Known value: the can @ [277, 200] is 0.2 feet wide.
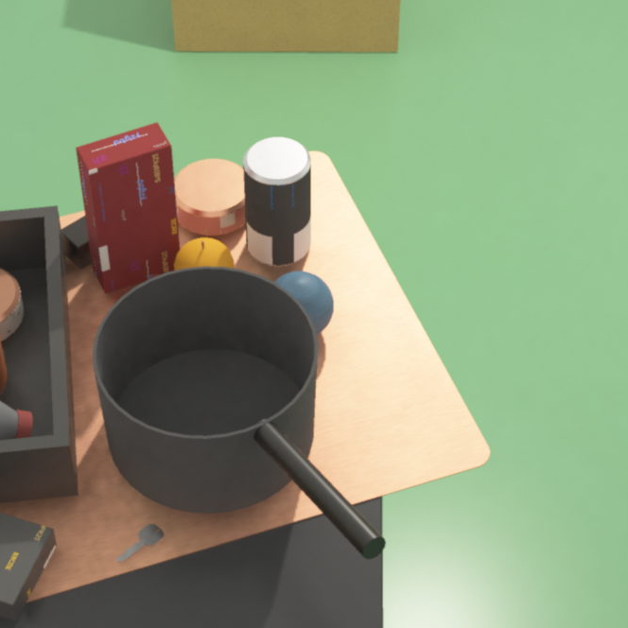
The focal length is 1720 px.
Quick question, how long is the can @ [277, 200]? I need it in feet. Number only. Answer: 0.4
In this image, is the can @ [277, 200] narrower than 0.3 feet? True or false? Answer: True.
